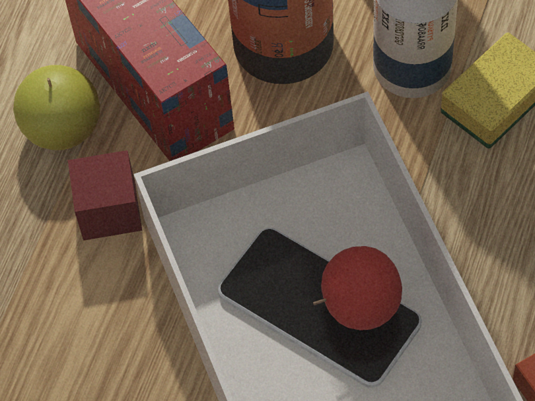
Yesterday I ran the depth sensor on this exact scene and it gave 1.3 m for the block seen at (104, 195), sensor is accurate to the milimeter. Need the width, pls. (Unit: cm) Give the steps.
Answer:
Depth = 130.0 cm (as stated)
Endpoints: (73, 200), (135, 190)
Span in pixels = sqrt((135 - 73)**2 + (200 - 190)**2) = 63 px
Focal length ~ 1690 px
Actual span = depth * span in pixels / focal length = 130.0 * 63 / 1690 = 4.8 cm
